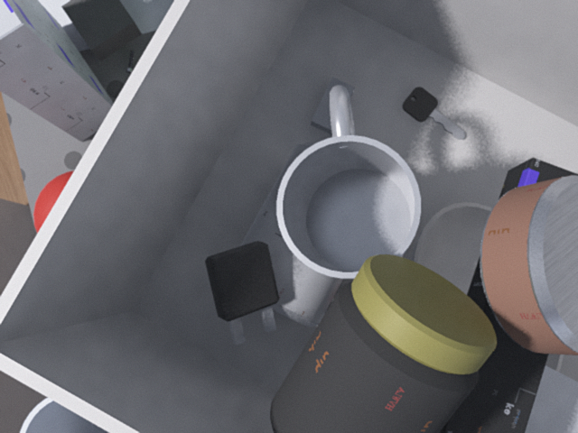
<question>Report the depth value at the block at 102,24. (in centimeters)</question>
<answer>45 cm.</answer>
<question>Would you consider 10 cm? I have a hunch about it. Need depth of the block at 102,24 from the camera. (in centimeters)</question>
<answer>45 cm.</answer>
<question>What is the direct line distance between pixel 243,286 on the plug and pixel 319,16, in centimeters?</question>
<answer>24 cm.</answer>
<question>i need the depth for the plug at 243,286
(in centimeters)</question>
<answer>35 cm.</answer>
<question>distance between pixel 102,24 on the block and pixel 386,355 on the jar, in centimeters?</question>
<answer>34 cm.</answer>
